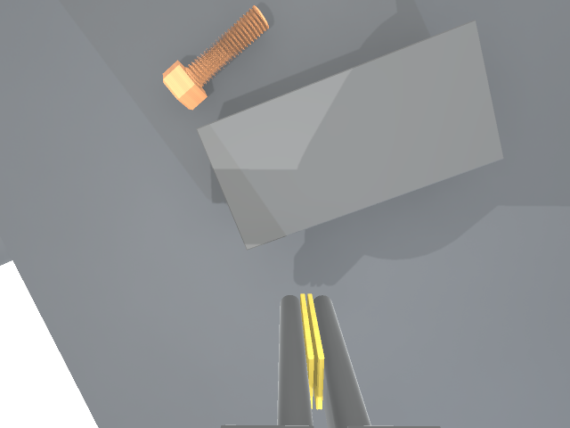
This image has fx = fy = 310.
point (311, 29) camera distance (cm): 13
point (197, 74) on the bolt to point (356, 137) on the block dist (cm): 7
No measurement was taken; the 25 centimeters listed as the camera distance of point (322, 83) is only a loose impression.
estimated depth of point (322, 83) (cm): 11
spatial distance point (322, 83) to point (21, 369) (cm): 143
